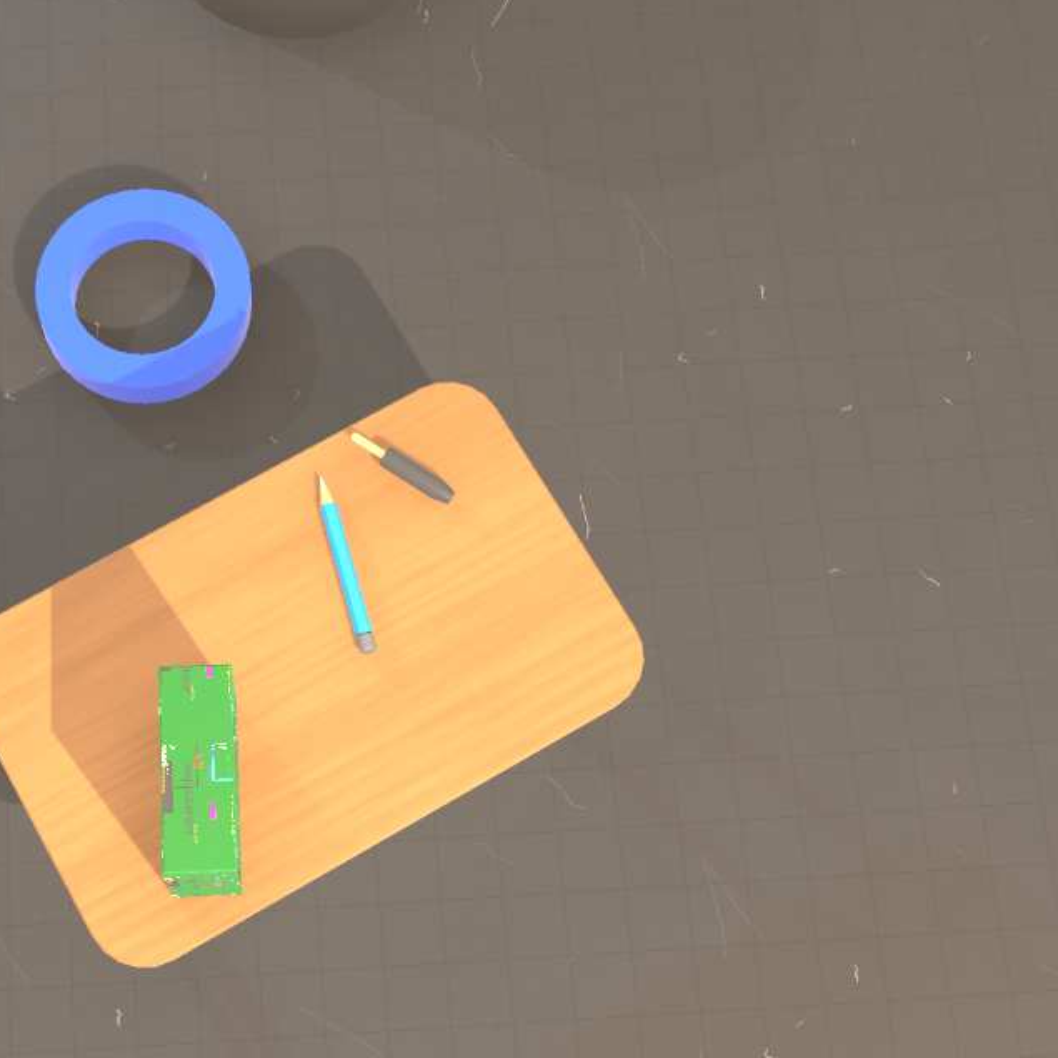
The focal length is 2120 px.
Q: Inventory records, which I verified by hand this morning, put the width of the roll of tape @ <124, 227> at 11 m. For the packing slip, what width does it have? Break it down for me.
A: 11 m can't be right, so I'll go by the picture.
Distance ≈ 110.9 cm
Edge pixels: (35, 295), (250, 295)
Size in the image = 250 - 35 = 215 px
True size = distance · size in the image / focal length = 110.9 · 215 / 2120 = 11.2 cm
